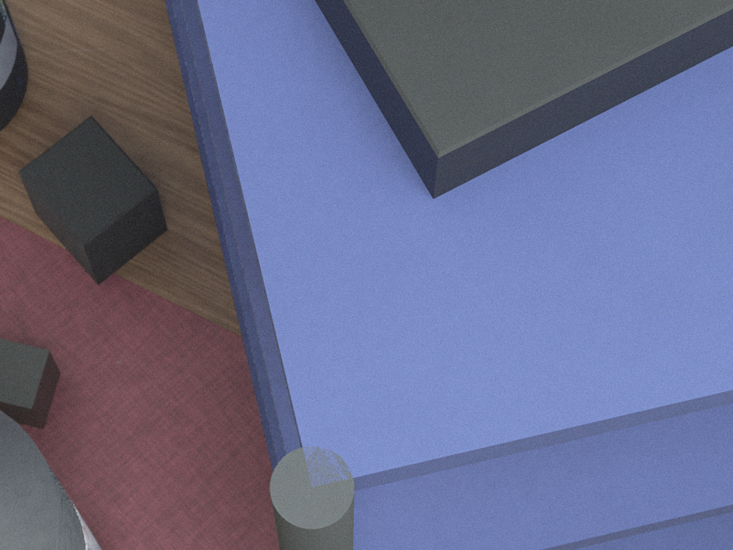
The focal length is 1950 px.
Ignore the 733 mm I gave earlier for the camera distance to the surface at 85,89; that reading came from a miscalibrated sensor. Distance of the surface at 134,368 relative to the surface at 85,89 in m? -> around 0.144 meters
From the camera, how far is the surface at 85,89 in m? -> around 0.949 meters
